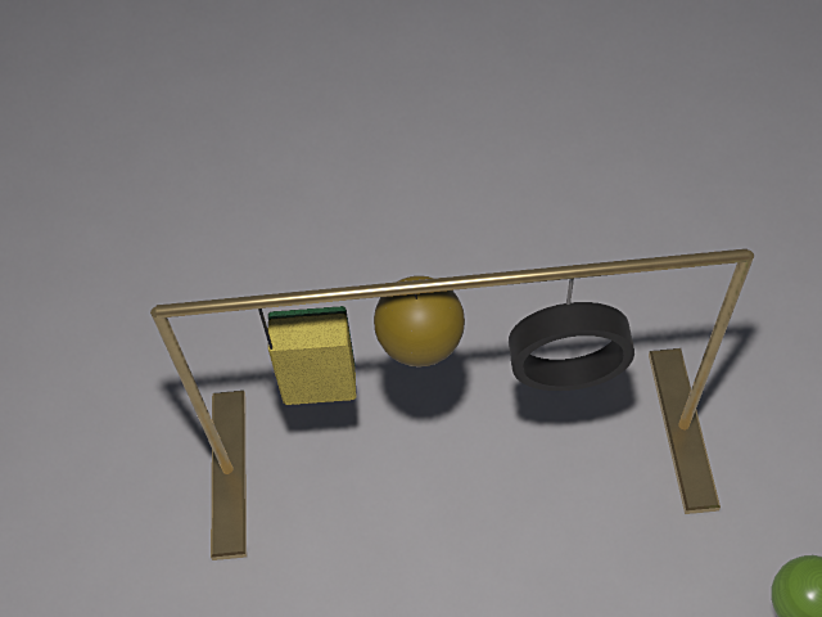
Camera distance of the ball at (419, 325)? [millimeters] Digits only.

786

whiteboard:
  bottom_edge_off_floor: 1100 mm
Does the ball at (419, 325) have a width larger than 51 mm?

yes

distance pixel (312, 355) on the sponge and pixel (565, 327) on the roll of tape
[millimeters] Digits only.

190

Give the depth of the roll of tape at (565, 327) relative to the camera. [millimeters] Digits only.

802

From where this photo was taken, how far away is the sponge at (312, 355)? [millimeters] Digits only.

839

